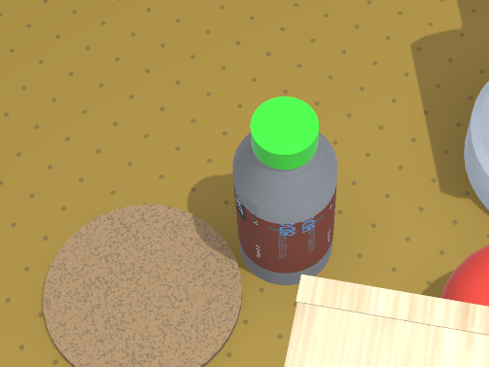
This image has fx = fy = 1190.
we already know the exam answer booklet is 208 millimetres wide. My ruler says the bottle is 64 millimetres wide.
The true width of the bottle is 64 millimetres.
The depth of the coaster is 825 millimetres.
